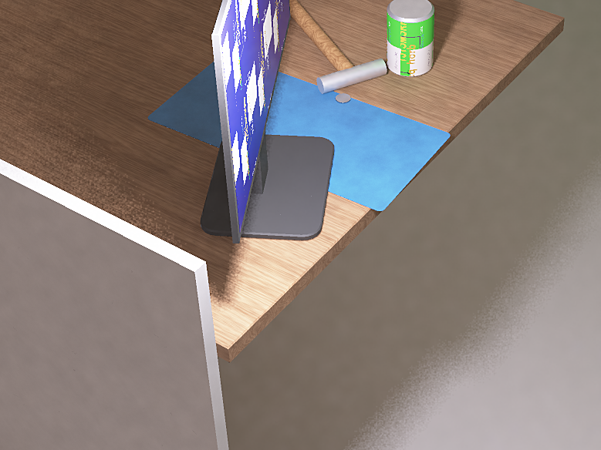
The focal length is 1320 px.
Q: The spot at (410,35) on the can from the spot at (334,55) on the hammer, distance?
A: About 0.14 m
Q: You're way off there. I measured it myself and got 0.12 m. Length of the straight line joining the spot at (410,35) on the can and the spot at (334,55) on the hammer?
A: 0.12 m
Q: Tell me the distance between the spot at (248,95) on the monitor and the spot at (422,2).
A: About 0.45 m
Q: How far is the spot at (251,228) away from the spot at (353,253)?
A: About 0.93 m
